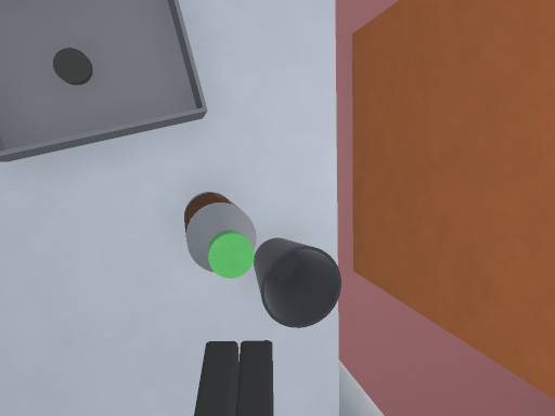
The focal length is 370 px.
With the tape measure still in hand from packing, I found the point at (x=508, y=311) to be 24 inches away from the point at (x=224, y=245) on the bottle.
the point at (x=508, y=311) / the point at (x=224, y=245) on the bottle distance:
24 inches
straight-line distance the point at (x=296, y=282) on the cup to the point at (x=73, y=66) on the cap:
12 inches
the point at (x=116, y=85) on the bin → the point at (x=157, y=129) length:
2 inches
